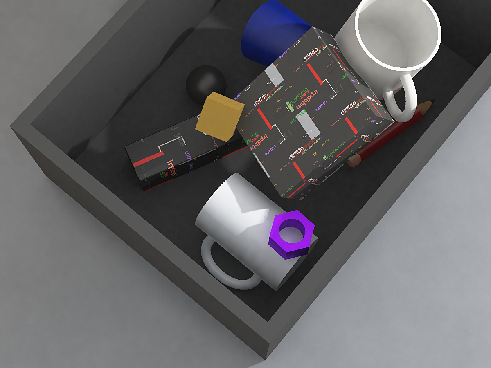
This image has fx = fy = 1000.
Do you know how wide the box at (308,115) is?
0.124 meters
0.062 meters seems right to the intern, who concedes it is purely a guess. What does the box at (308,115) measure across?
0.124 meters
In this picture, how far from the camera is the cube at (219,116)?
0.938 meters
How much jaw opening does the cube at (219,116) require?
0.035 meters
